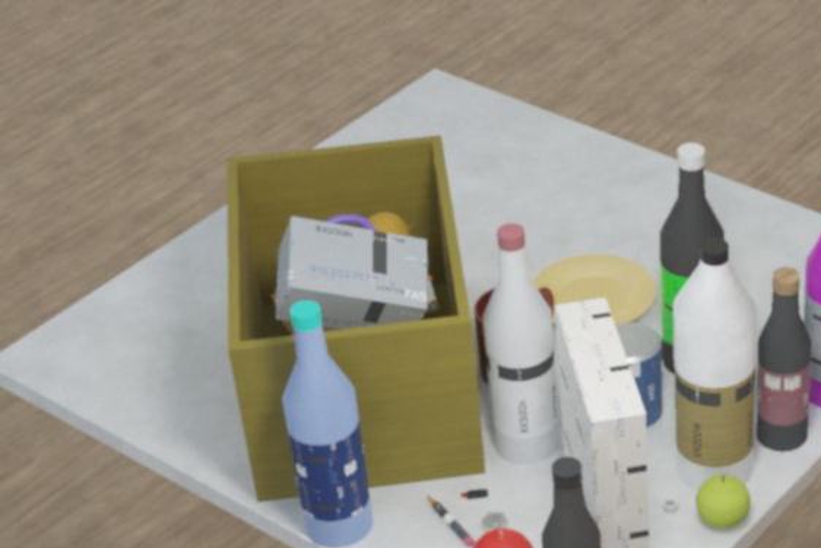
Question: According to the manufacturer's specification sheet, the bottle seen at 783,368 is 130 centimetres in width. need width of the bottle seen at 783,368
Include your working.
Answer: 130 centimetres can't be right, so I'll go by the picture.
Depth ≈ 224.5 cm
Edge pixels: (757, 359), (810, 359)
Apparent size = 810 - 757 = 53 px
Focal length ≈ 2010 px
Real size = depth × apparent size / focal length = 224.5 × 53 / 2010 = 5.9 cm
